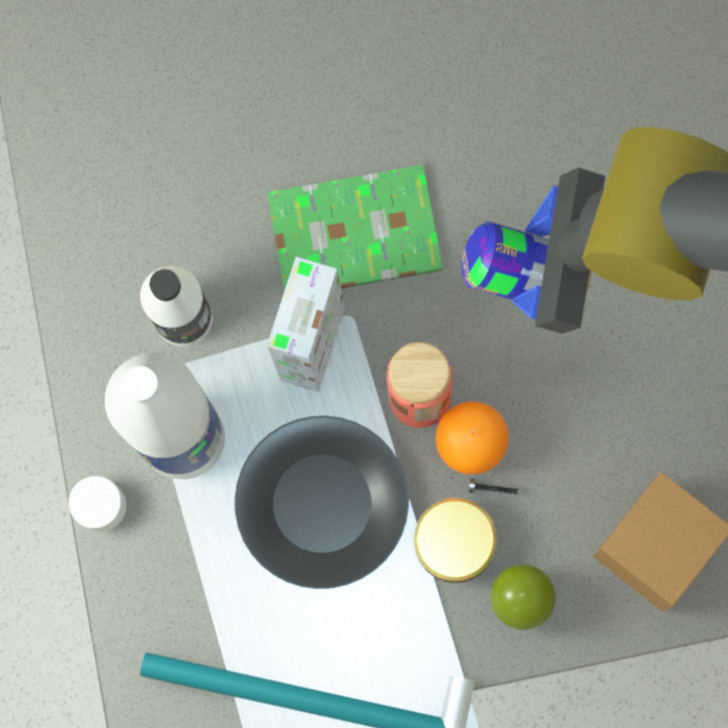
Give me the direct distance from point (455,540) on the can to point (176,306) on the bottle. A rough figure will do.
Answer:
37 cm
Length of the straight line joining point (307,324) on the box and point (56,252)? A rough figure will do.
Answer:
36 cm
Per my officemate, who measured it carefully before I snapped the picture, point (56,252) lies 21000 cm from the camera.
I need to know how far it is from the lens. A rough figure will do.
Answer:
About 204 cm, going by the photo. Is 21000 cm a typo?
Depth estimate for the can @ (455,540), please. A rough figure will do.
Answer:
193 cm
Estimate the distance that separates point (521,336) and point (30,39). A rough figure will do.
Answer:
63 cm
